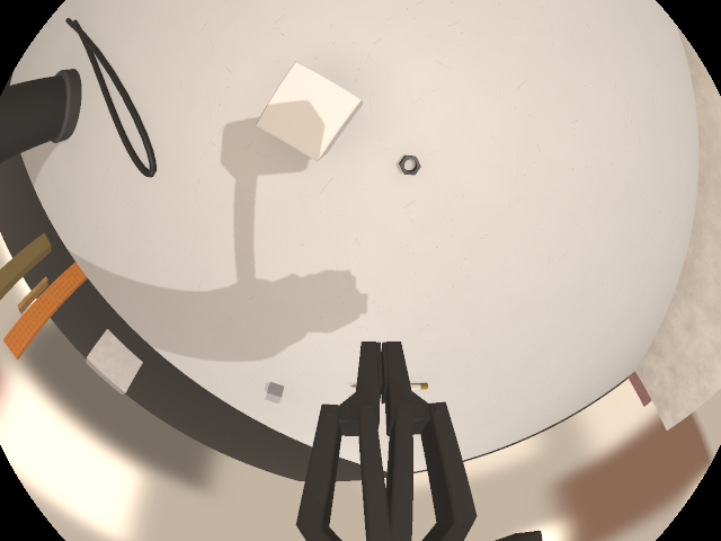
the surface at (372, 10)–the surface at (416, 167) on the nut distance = 11.9 cm
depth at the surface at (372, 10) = 9.9 cm
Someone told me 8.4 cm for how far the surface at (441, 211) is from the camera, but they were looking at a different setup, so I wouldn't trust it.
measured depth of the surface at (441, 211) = 18 cm
